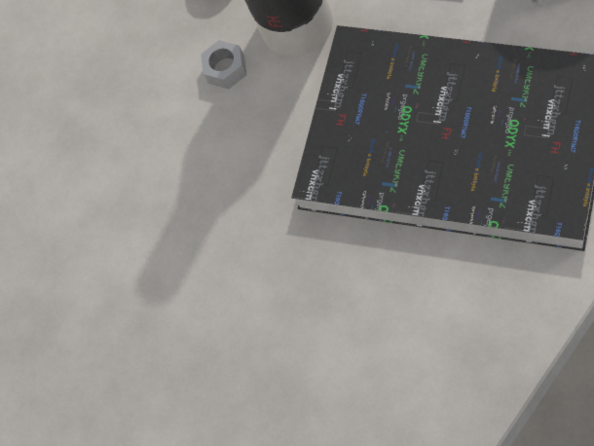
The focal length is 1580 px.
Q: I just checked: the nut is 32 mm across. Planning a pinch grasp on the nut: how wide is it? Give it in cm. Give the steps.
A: True size = 3.2 cm (given)
Answer: 3.2 cm
